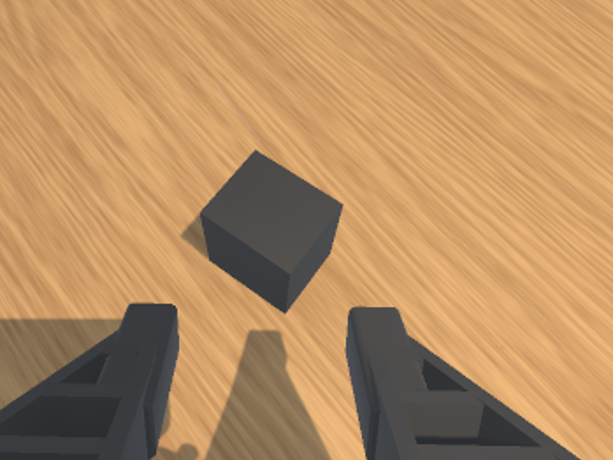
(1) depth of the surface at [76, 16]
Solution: about 23.9 cm
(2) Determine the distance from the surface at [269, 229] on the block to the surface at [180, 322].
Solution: about 4.9 cm
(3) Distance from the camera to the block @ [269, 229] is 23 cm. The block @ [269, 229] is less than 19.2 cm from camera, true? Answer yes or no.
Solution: no
